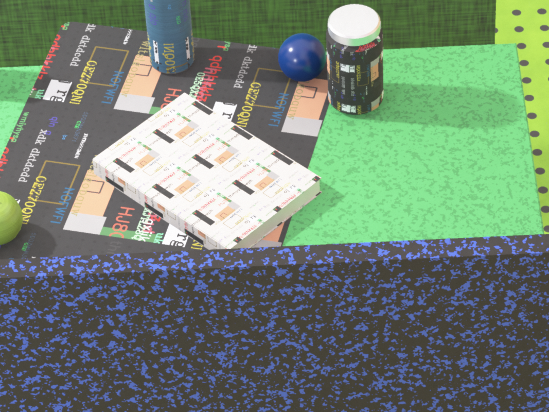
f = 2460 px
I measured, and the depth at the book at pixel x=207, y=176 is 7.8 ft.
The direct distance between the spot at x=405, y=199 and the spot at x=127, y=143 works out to 0.9 ft.
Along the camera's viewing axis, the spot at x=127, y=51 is 8.3 ft out.
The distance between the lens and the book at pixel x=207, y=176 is 7.8 ft.
